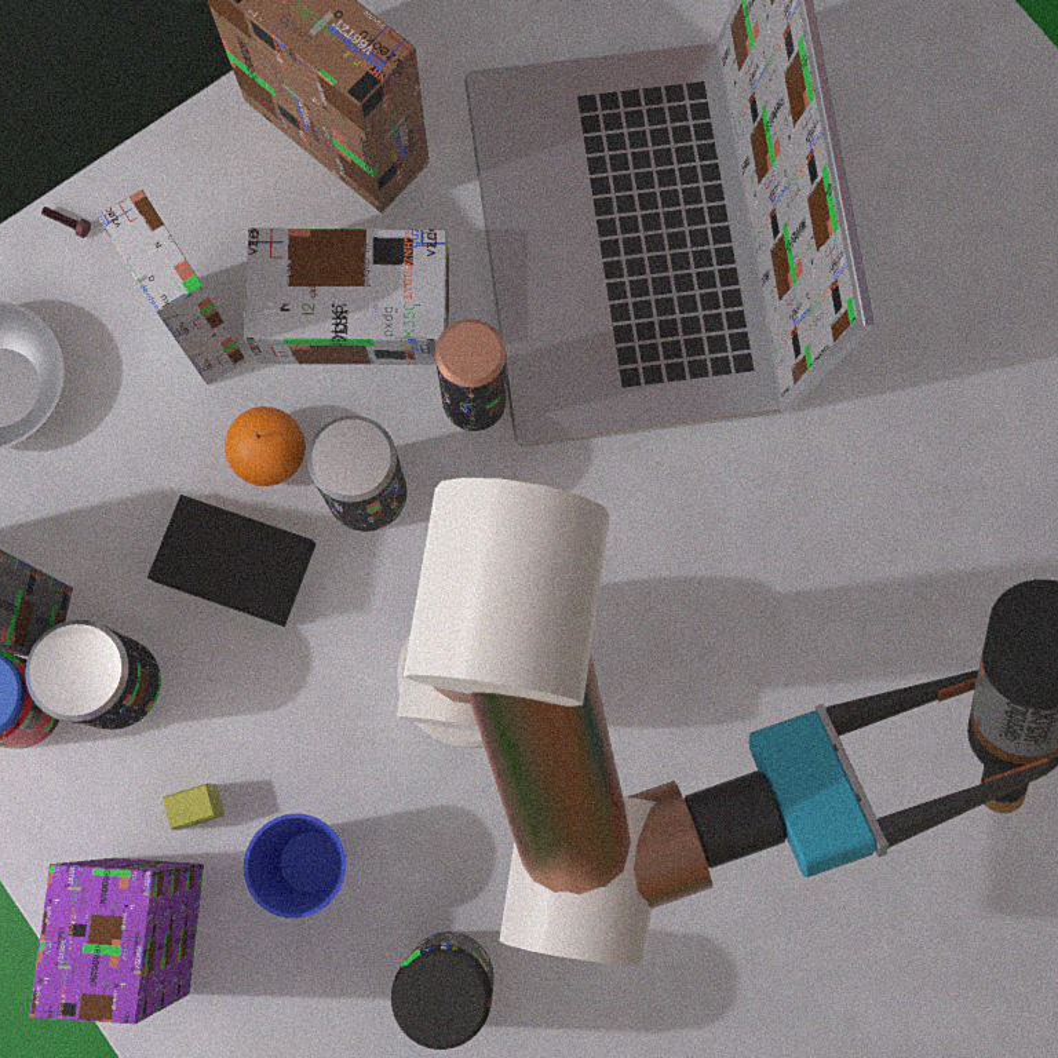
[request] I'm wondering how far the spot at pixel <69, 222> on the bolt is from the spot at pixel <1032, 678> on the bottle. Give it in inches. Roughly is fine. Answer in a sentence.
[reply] My estimate is 34 inches.
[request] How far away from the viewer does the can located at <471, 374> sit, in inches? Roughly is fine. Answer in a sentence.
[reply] I'd estimate 42 inches.
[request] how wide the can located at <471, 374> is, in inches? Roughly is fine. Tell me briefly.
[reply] 2 inches
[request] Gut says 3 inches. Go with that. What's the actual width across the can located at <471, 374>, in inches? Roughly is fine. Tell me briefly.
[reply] Just about 2 inches.
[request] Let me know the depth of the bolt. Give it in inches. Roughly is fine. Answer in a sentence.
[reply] It's 48 inches away.
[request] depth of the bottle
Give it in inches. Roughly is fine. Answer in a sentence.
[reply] I'd say 31 inches.
